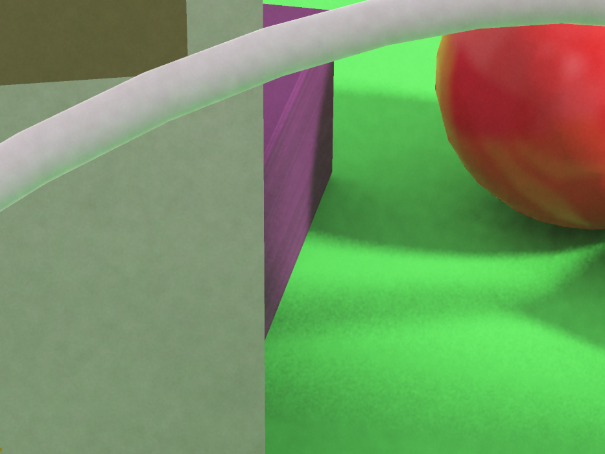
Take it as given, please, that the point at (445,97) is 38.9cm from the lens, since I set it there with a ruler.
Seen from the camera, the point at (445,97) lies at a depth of 38.9cm.
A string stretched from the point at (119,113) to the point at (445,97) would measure 17.6cm.
